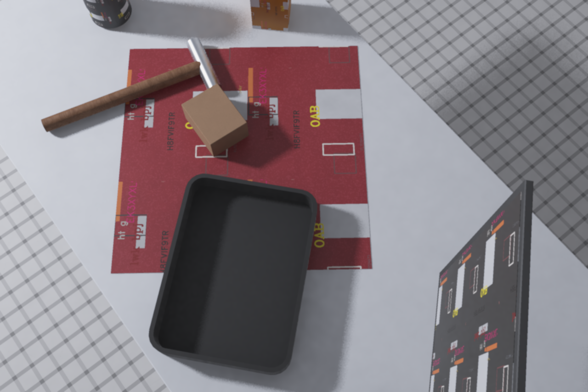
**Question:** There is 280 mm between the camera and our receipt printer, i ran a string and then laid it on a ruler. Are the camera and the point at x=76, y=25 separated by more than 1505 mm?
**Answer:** no

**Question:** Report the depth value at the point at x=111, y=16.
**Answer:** approximately 1182 mm

